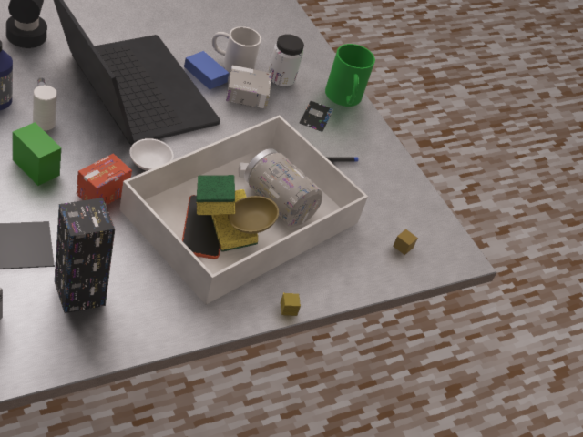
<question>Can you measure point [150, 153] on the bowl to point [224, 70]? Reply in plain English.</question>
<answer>It's about 0.3 metres.</answer>
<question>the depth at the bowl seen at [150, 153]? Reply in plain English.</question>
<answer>Estimated at 1.88 metres.</answer>
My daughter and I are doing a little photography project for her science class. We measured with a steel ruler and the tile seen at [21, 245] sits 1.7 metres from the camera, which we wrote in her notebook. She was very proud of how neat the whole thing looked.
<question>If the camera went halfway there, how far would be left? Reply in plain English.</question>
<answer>That would be 0.85 metres.</answer>
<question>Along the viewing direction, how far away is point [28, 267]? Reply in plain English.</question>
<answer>That's 1.67 metres.</answer>
